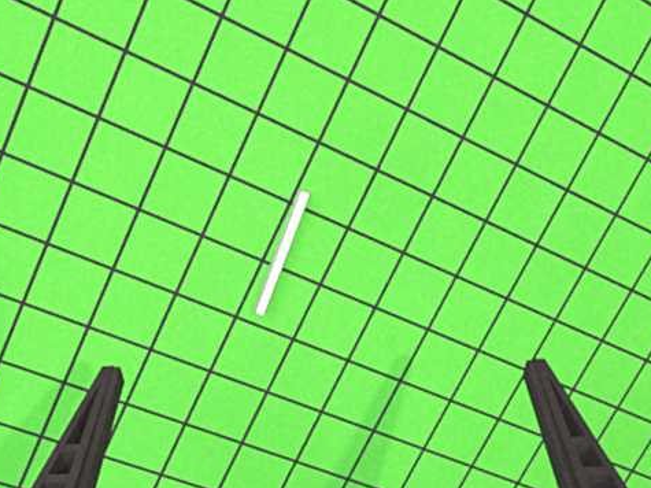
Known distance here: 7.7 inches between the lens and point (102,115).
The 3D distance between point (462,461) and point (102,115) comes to 6.7 inches.
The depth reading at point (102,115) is 7.7 inches.
